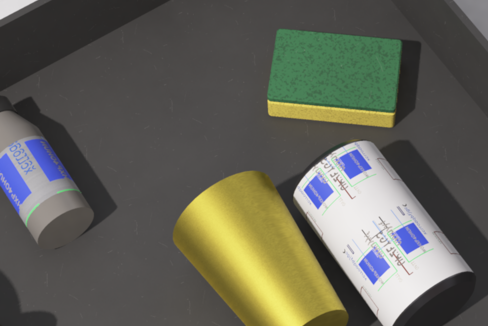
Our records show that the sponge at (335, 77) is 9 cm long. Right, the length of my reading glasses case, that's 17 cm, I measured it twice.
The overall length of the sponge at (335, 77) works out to 9 cm.
